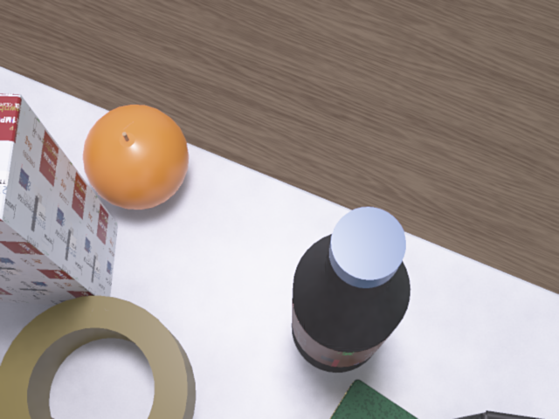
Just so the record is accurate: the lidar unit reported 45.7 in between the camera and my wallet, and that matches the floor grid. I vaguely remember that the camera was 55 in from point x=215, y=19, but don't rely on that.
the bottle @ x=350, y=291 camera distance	13.9 in
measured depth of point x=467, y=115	62.1 in
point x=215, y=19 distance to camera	64.6 in
